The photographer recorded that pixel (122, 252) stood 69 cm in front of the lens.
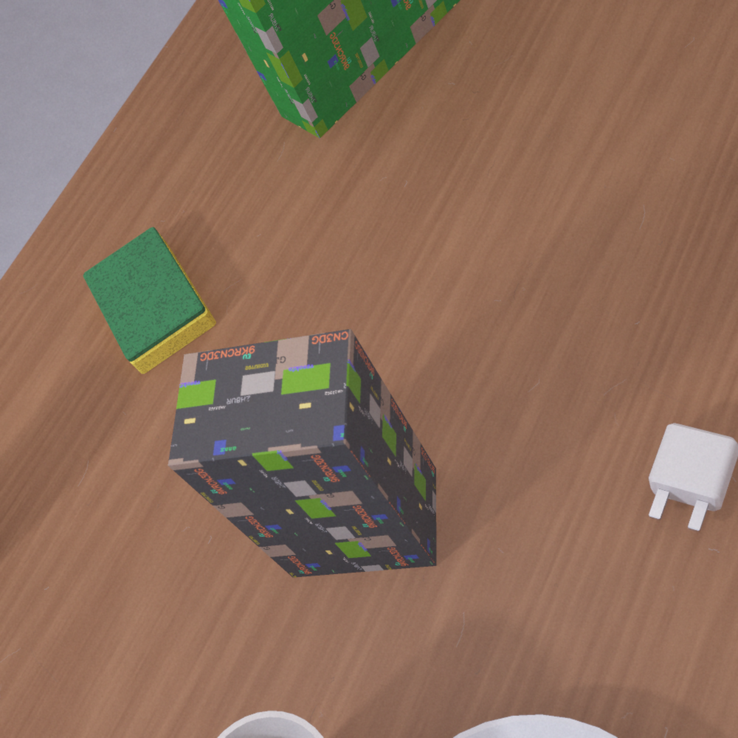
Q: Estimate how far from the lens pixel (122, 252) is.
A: 69 cm.
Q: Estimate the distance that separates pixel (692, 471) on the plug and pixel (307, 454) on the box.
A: Approx. 19 cm.
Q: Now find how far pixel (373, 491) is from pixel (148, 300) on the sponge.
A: Approx. 27 cm.
